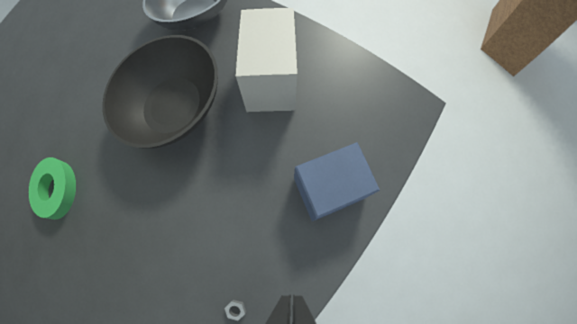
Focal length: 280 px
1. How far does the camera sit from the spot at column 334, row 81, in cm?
Its depth is about 28.6 cm.
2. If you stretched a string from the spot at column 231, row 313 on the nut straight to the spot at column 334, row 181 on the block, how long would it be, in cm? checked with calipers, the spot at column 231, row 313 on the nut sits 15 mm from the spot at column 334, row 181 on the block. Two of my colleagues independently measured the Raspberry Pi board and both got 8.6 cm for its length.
About 14.7 cm, going by the photo. Is 15 mm a typo?
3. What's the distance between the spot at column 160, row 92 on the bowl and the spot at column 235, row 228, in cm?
Roughly 16.7 cm in a straight line.
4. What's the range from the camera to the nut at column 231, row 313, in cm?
I'd estimate 22 cm.
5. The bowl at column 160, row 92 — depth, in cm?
About 27.8 cm from the camera.
